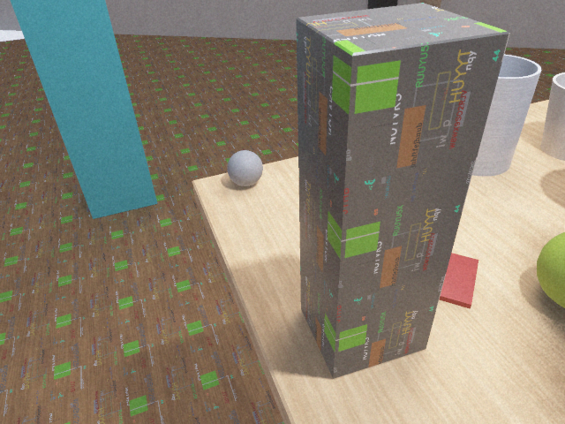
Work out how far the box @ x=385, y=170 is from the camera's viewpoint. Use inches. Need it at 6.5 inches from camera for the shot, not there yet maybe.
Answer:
about 7.9 inches
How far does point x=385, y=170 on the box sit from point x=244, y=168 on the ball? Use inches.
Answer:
about 10.9 inches
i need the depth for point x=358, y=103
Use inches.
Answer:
about 7 inches
